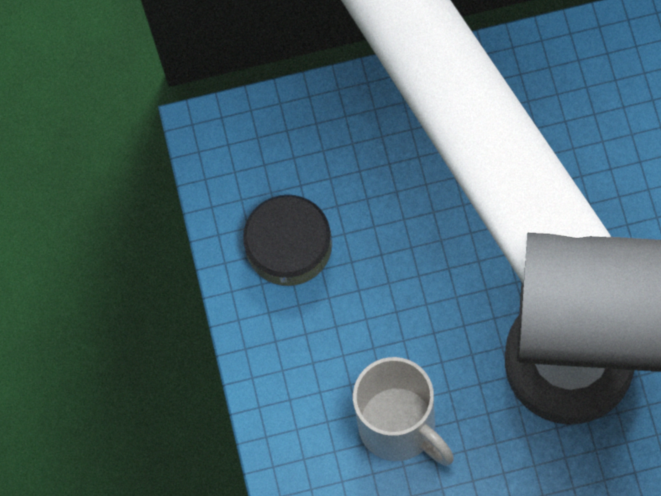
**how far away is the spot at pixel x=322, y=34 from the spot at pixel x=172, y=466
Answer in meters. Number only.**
0.61

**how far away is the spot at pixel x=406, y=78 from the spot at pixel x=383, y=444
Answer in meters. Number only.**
0.47

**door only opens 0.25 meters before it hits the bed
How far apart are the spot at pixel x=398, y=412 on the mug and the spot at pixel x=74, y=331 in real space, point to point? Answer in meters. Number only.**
0.92

